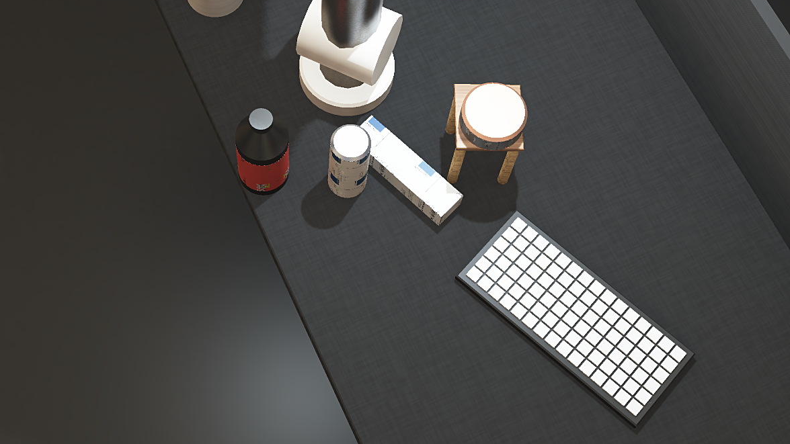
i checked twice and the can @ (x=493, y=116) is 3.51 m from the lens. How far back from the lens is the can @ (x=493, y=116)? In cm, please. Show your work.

Depth ≈ 351.0 cm, as given
So the depth is 351.0 cm.
